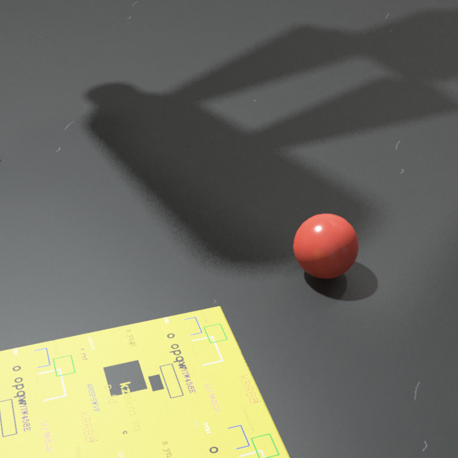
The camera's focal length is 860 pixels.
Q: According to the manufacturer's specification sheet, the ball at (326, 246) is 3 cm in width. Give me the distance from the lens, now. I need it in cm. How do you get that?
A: Physical span = 3.0 cm (as stated)
Edges: (294, 246), (358, 246)
Span in the image = 358 - 294 = 64 px
Distance = focal length × physical span / span in the image = 860 × 3.0 / 64 = 40.3 cm
